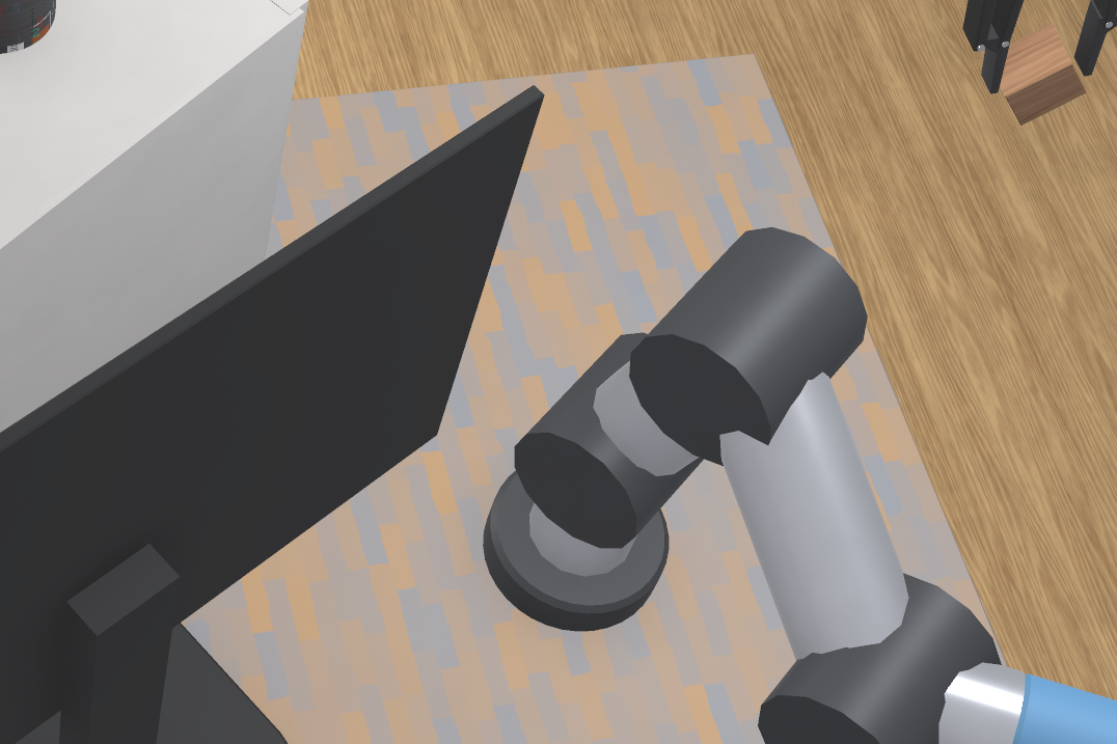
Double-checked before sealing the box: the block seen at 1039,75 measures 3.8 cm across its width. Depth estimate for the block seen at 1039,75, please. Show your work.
True span = 3.8 cm (from the question)
Opposite edges: (1003, 90), (1069, 58)
Span in the image = √((1069 − 1003)² + (90 − 58)²) = 73 px
Focal length ≈ 2250 px
Distance from the camera = focal length × true span ÷ span in the image = 2250 × 3.8 ÷ 73 = 117.1 cm
